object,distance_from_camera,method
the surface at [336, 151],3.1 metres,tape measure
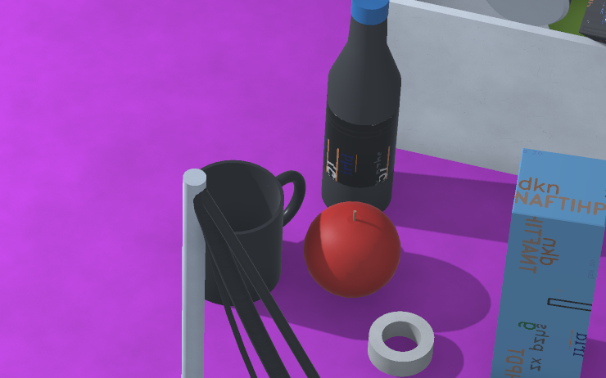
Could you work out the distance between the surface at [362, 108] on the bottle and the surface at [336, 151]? 0.08 metres.
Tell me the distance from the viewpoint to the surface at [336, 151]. 3.1 metres.
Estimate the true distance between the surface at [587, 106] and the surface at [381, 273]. 0.29 metres.
